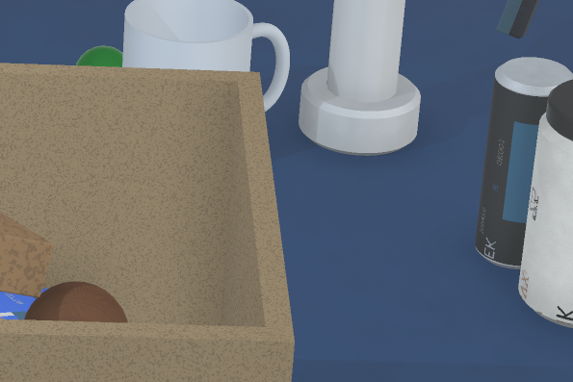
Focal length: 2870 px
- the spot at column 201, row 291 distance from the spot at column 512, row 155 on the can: 0.3 m.
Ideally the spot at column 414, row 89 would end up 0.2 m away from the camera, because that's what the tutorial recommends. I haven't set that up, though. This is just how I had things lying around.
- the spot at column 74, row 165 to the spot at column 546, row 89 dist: 0.4 m.
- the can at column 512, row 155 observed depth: 1.9 m.
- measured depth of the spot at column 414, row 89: 2.1 m.
